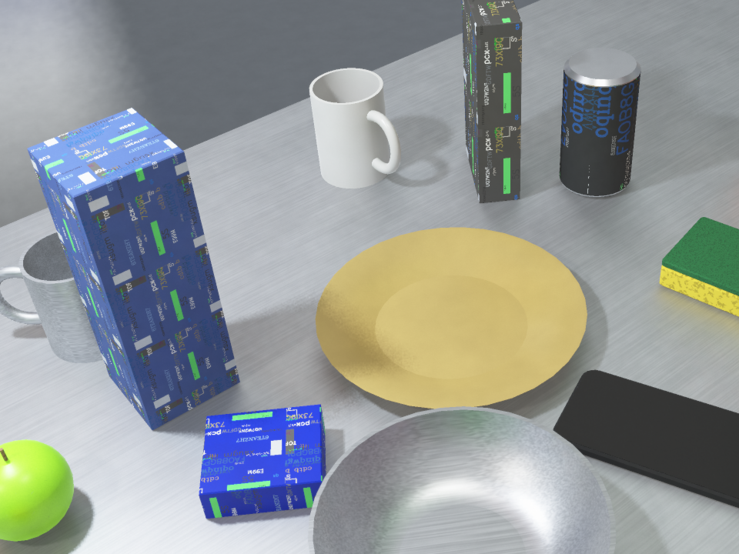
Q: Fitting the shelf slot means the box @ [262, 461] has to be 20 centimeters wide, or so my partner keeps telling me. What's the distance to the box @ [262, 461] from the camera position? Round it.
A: Around 66 centimeters.
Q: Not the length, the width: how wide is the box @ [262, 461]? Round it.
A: About 8 centimeters.
